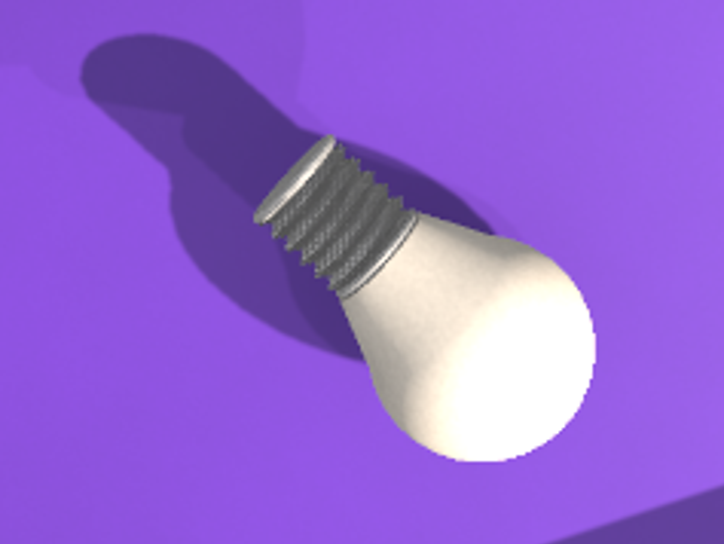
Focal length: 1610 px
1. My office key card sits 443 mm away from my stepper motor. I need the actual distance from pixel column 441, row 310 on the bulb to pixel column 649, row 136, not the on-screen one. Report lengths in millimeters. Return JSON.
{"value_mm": 37}
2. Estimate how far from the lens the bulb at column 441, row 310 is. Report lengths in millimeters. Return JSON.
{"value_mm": 182}
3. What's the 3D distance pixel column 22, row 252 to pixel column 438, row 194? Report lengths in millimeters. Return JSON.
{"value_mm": 53}
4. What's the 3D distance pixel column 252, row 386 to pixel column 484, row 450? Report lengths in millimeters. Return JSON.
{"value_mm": 39}
